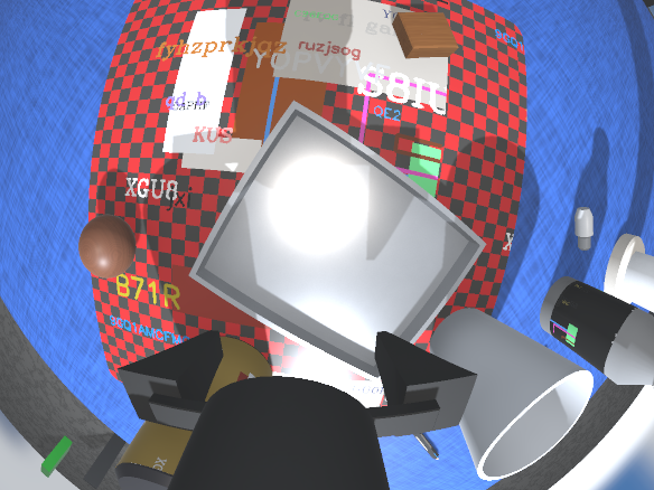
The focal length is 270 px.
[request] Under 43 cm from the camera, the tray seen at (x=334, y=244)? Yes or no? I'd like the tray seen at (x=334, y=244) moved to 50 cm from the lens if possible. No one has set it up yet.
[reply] yes
